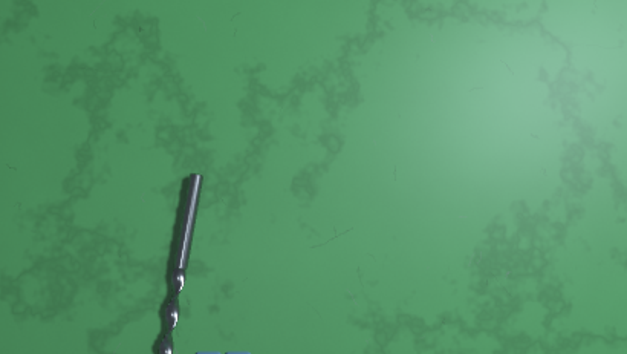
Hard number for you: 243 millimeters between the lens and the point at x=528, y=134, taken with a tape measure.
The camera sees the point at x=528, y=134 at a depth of 243 millimeters.
